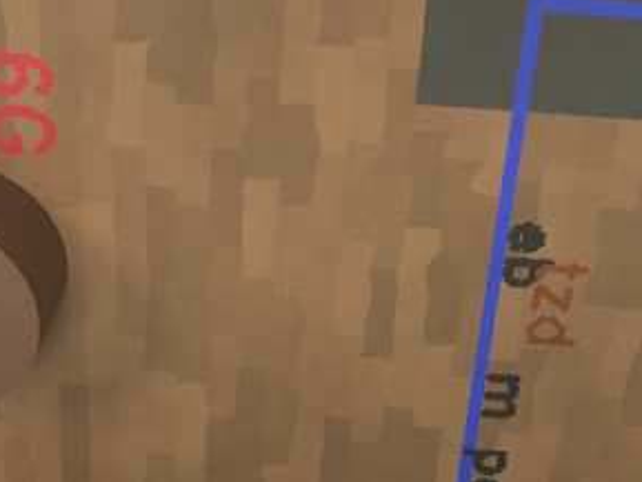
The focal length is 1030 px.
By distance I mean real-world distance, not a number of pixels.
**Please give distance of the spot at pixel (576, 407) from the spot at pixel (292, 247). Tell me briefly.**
9.3 centimeters or so.

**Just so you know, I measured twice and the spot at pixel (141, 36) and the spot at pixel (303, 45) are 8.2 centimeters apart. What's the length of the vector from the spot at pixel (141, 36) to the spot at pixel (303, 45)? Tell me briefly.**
8.2 centimeters

